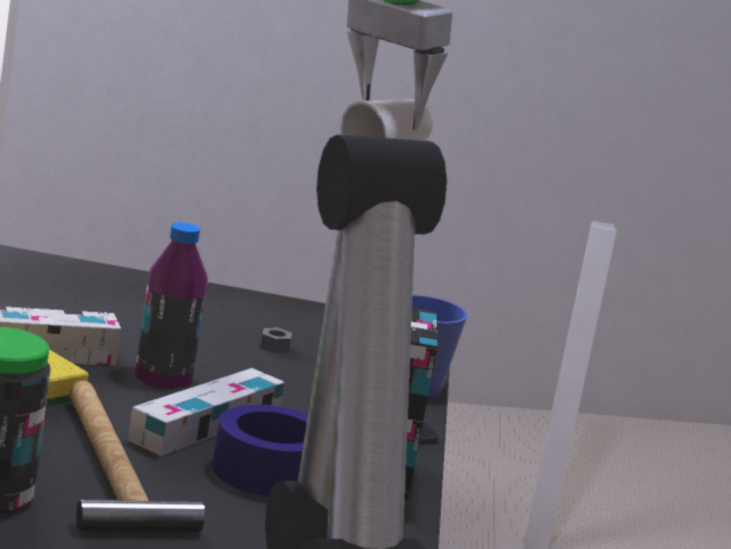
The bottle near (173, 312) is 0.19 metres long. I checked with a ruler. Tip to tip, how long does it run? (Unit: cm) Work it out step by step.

Real size = 19.0 cm (as stated)
There's nothing to calculate: the length is 19.0 cm.
